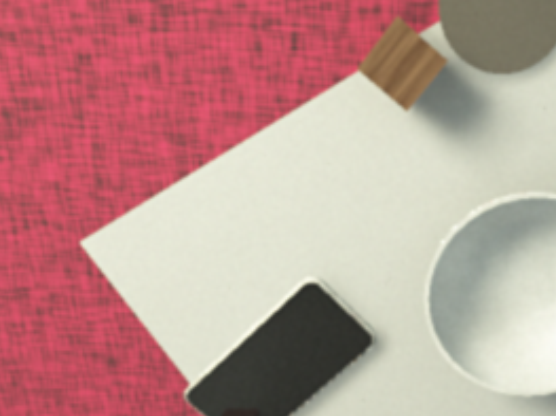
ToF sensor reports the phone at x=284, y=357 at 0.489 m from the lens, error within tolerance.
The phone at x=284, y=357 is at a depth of 0.489 m.
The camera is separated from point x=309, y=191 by 0.461 m.
